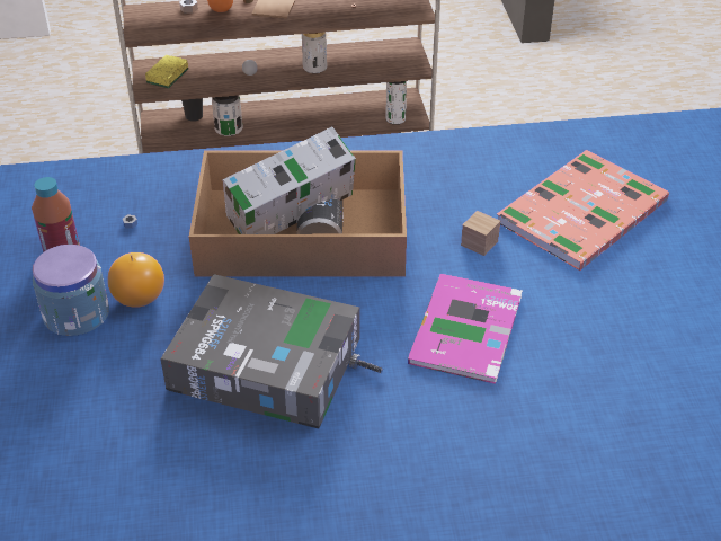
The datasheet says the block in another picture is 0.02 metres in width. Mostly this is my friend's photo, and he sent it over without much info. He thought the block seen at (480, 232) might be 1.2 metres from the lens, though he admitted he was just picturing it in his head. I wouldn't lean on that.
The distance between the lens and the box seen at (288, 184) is 1.48 metres.
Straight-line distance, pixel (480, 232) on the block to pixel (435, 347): 0.21 metres.
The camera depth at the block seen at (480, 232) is 1.55 metres.
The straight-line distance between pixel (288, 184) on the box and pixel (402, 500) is 0.47 metres.
